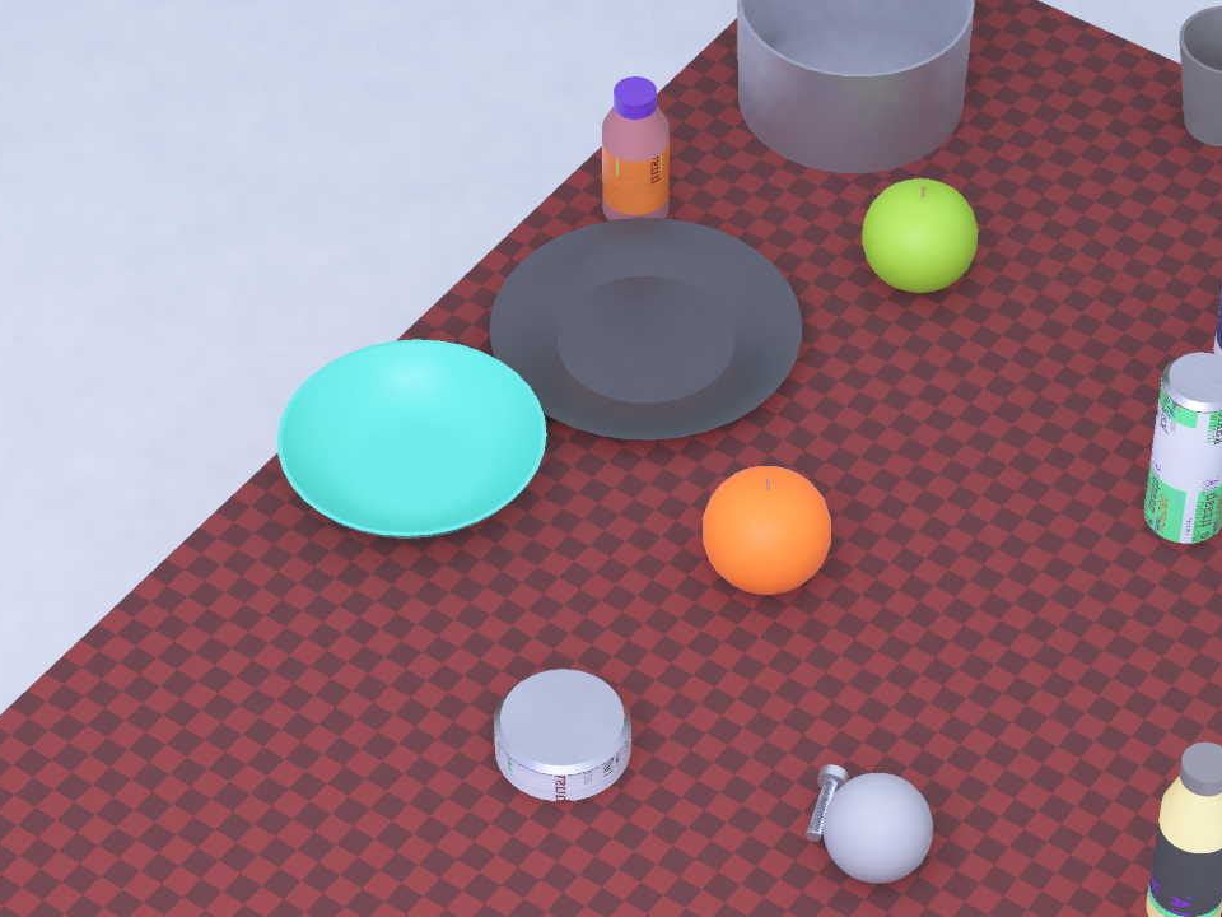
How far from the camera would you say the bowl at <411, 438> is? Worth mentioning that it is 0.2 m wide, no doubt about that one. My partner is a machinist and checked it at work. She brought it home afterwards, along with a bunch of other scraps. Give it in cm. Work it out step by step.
Real size ≈ 20.0 cm (given)
Edges: (278, 439), (545, 439)
Size in pixels = 545 − 278 = 267 px
Focal length ≈ 3950 px
Depth = focal length × real size ÷ size in pixels = 3950 × 20.0 ÷ 267 = 295.9 cm
